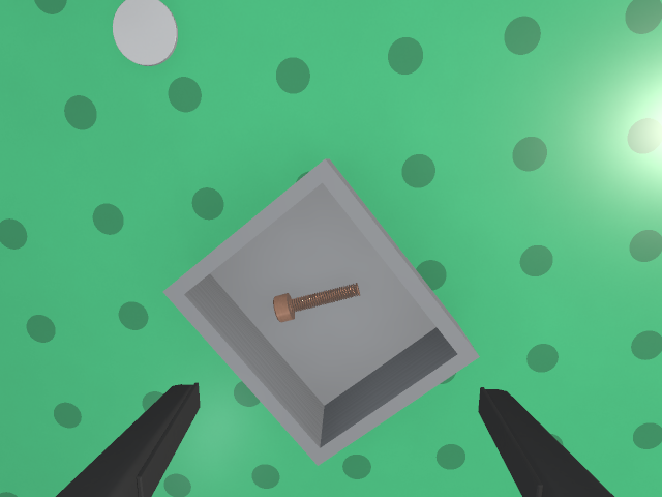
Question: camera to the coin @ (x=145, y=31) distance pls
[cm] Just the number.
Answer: 16.8

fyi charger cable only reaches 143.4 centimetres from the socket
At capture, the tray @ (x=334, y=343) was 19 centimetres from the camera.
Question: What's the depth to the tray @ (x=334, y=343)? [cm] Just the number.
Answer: 19

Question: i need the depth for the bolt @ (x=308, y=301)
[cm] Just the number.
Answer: 17.9

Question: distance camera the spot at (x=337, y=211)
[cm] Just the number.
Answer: 17.8

